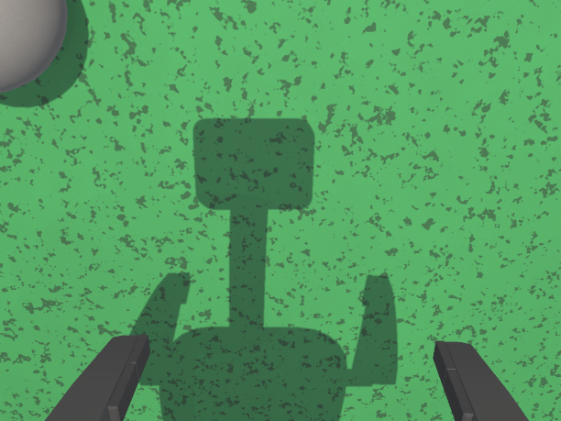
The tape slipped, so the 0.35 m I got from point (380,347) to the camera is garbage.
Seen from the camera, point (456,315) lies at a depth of 0.241 m.
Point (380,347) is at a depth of 0.249 m.
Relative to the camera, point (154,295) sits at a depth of 0.236 m.
